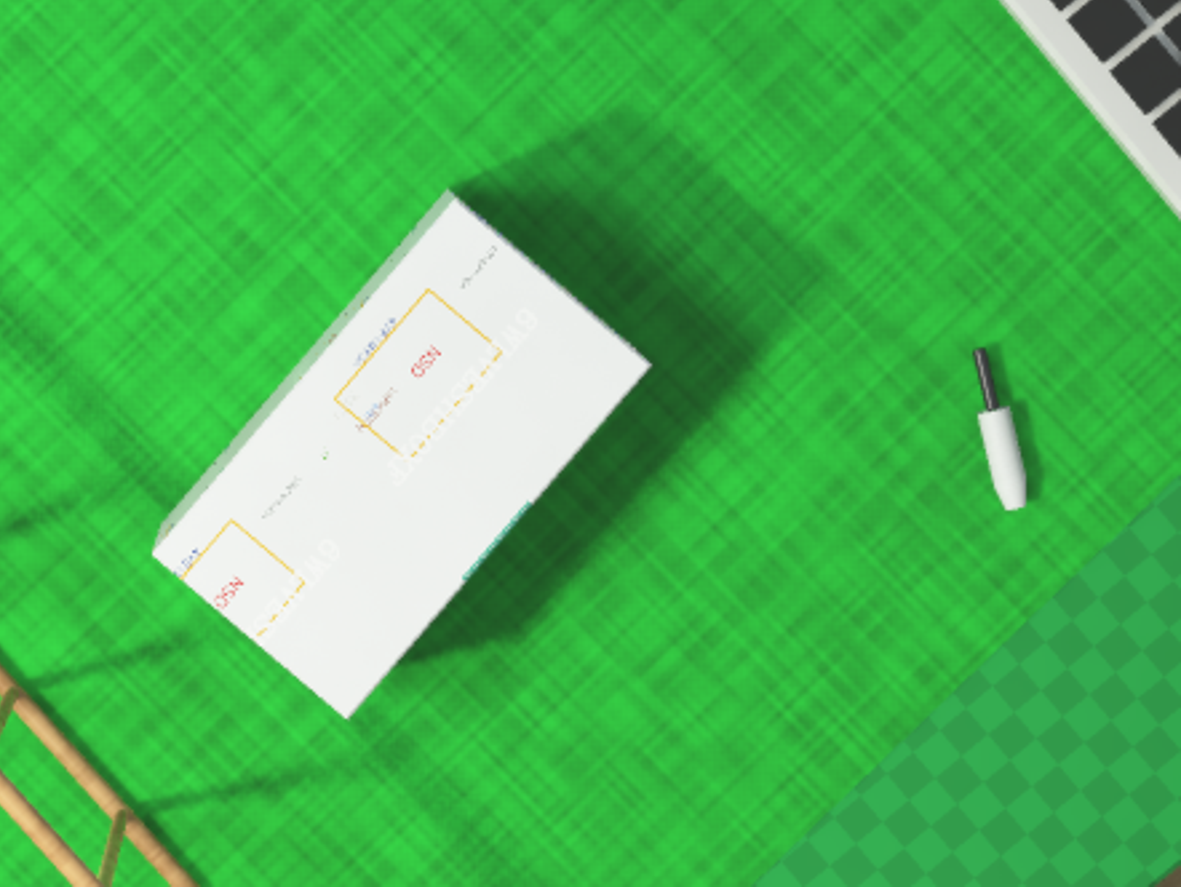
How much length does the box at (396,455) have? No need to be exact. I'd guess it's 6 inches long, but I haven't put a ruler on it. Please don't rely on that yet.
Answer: approx. 5 inches
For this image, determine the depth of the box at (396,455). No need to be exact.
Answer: approx. 44 inches
